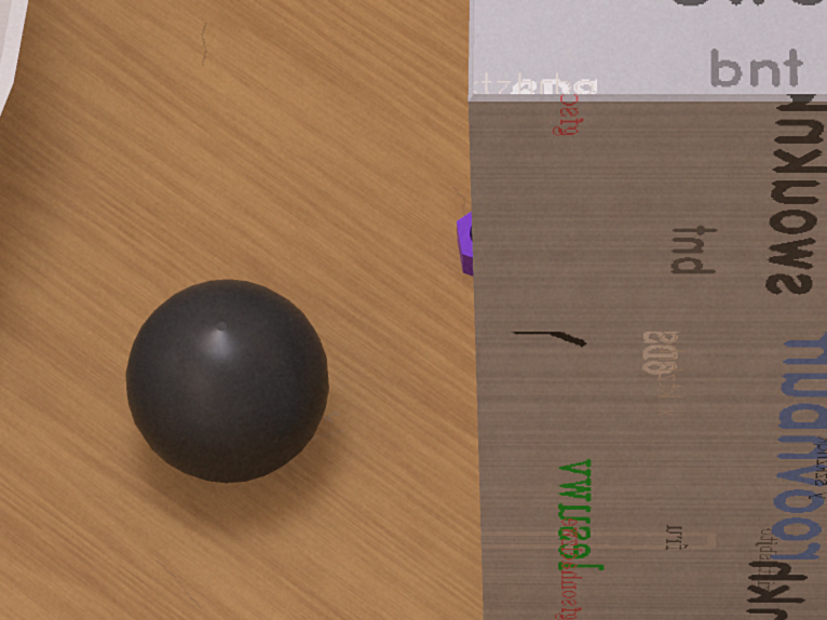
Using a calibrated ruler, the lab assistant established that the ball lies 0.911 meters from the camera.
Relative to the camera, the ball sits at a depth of 0.911 meters.
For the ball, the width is 0.036 meters.
